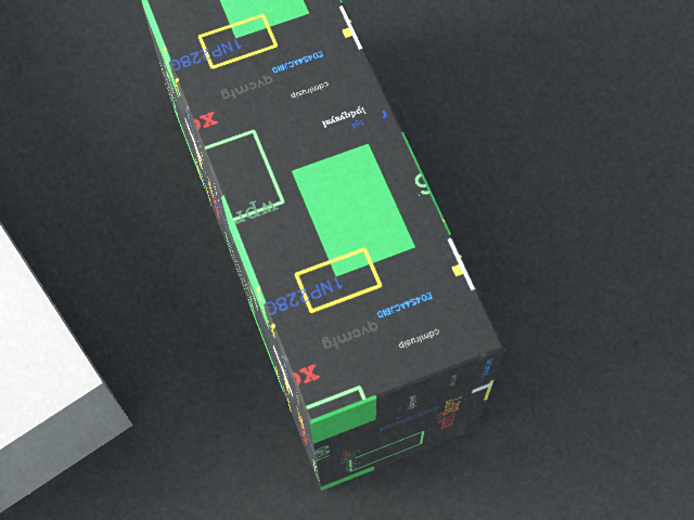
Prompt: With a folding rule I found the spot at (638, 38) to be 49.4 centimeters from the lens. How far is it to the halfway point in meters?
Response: 0.247 m

